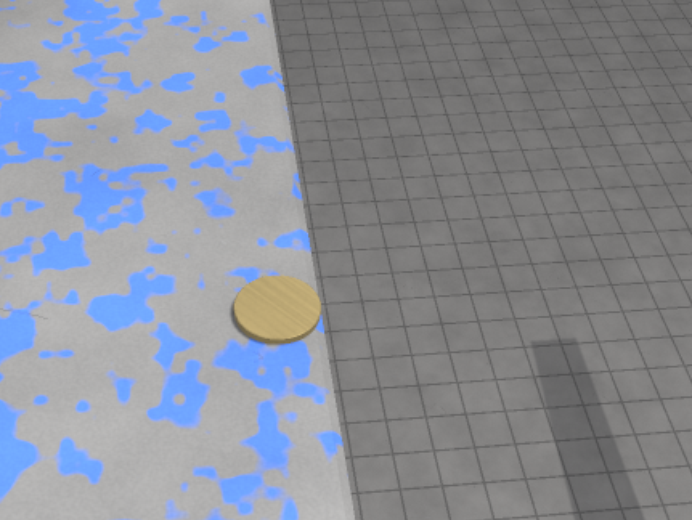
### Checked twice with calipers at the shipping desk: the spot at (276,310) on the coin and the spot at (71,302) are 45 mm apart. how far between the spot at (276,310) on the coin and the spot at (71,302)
45 mm

